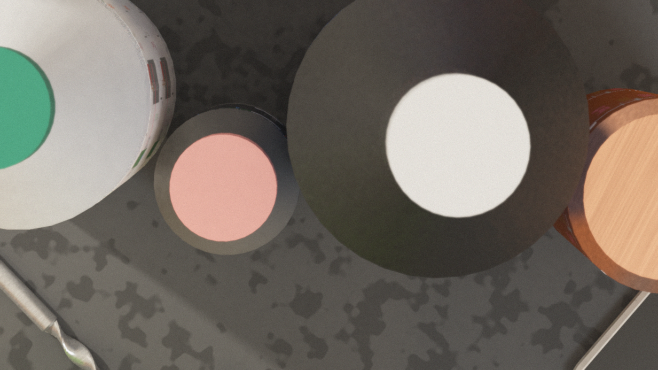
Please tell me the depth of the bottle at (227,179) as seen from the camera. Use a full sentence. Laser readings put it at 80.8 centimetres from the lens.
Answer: The bottle at (227,179) has a depth from the camera of 80.8 centimetres.
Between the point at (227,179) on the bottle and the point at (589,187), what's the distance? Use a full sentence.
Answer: Measured in 3D, the distance from the point at (227,179) on the bottle to the point at (589,187) is 10.4 centimetres.
